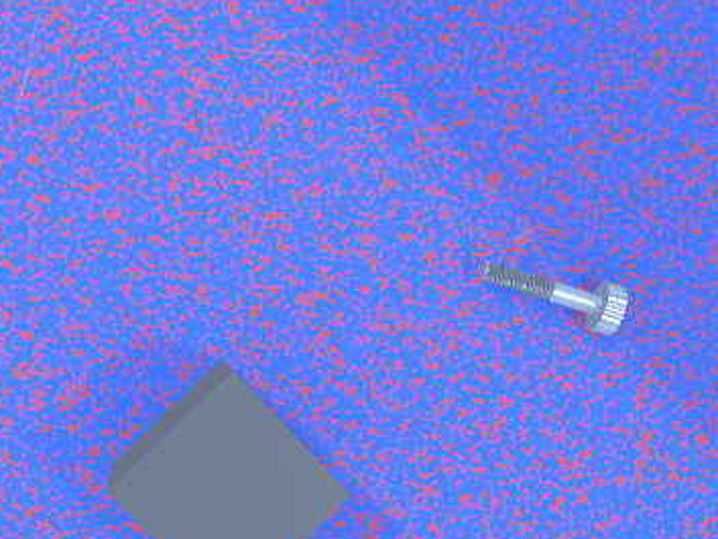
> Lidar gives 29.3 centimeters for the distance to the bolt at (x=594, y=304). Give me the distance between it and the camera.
29.3 centimeters
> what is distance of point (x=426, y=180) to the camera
Roughly 29.4 centimeters
